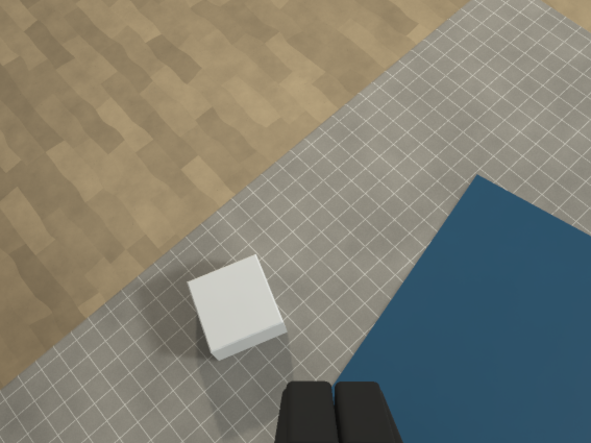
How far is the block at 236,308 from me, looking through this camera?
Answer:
35.4 cm or so.
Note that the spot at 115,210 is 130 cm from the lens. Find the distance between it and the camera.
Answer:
From what you told me, 130 cm.
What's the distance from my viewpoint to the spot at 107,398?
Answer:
35.4 cm.
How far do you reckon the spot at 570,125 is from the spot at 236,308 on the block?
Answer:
24.7 cm
